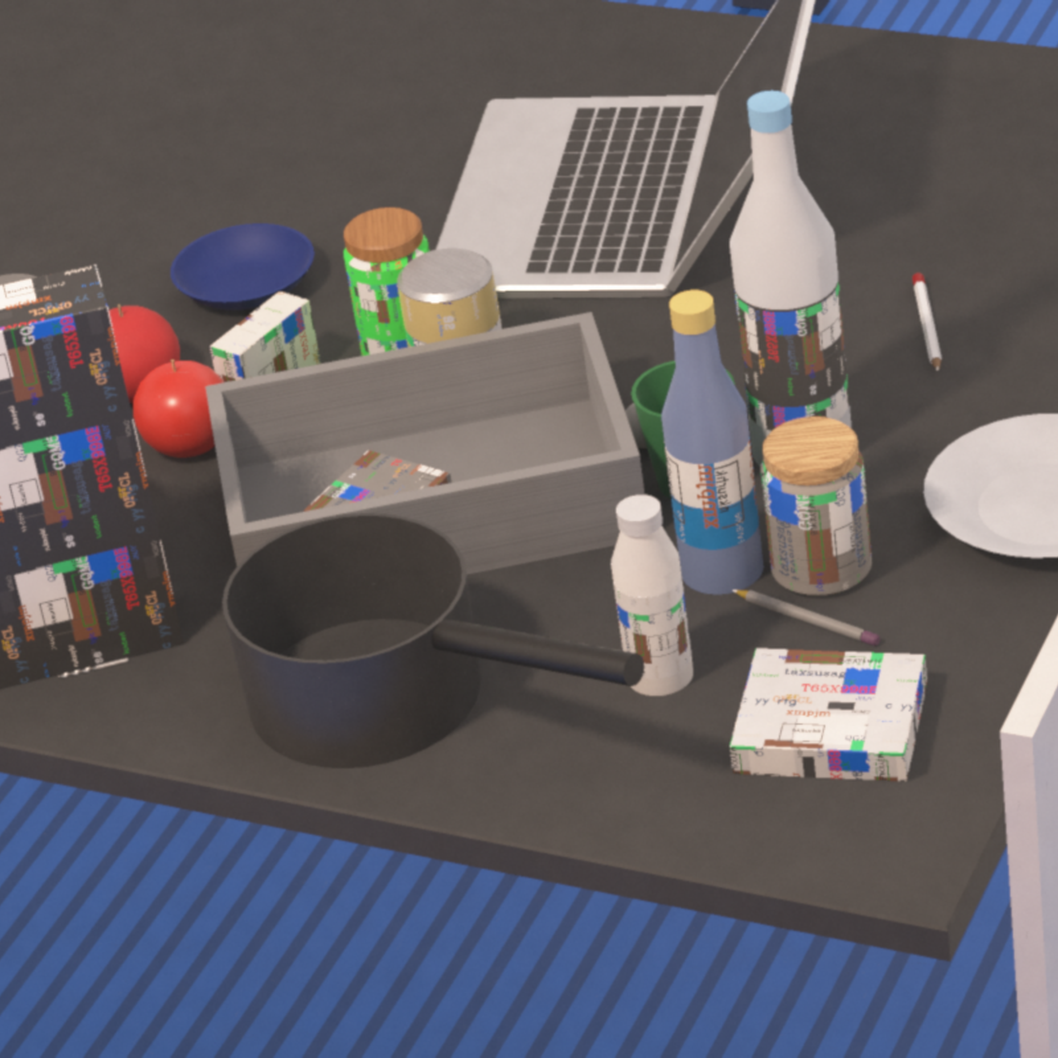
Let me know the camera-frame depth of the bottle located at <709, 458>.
Estimated at 2.61 meters.
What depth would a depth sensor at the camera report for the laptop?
The laptop sits about 3.14 meters away.
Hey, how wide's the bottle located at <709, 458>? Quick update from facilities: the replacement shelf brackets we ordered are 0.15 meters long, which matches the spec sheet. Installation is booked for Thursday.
Approximately 0.06 meters.
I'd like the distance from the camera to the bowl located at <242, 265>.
Depth: 3.11 meters.
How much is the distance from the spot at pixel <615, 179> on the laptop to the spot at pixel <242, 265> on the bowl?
I get 0.32 meters.
